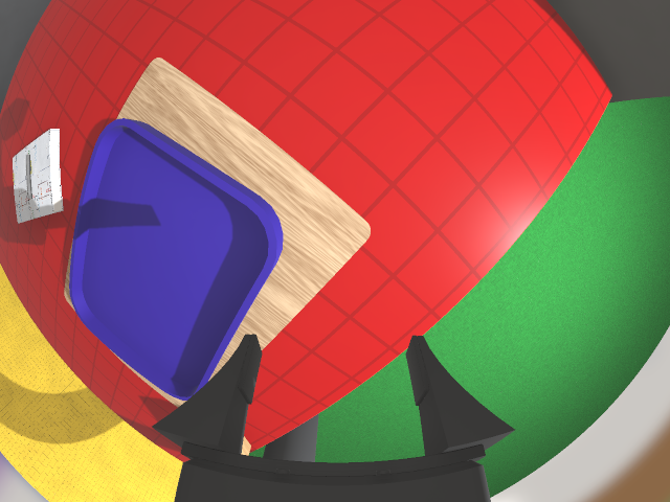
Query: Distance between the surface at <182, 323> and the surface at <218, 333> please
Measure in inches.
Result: Roughly 1.8 inches.
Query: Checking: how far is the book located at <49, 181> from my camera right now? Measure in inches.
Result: Roughly 7.8 inches.
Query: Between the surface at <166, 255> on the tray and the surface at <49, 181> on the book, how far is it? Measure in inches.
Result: Roughly 9.3 inches.
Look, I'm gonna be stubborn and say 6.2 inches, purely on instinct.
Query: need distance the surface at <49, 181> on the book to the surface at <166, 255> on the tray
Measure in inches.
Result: Roughly 9.3 inches.
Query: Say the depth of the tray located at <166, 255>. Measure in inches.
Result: Roughly 9.3 inches.
